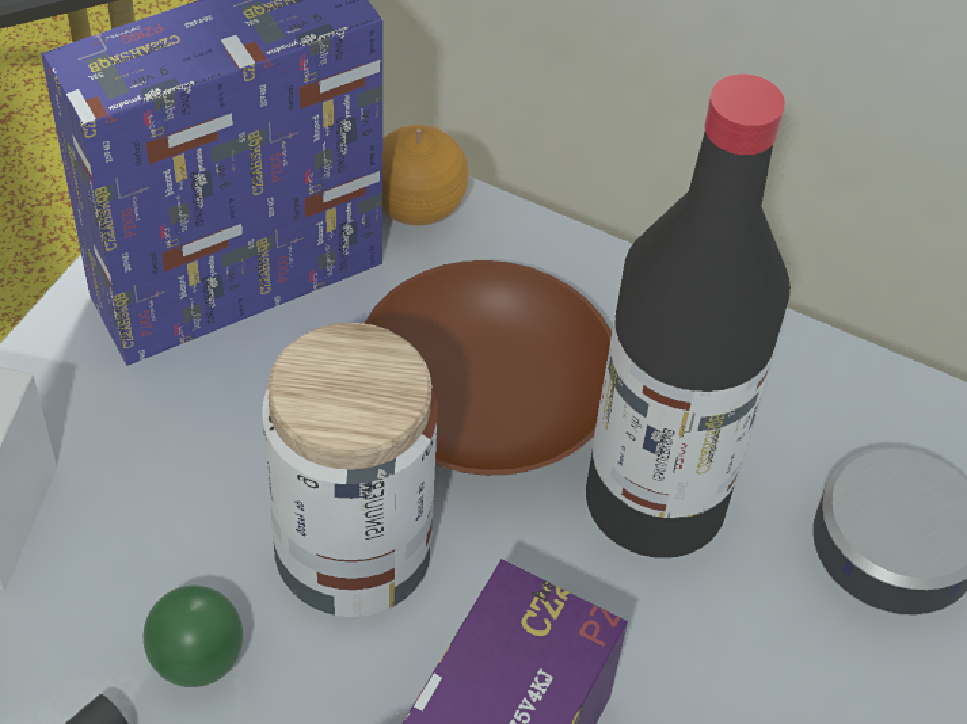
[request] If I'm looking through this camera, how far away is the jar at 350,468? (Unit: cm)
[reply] I'd say 78 centimeters.
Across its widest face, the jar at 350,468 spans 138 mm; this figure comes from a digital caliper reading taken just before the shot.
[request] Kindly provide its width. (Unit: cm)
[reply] It's 13.8 centimeters.
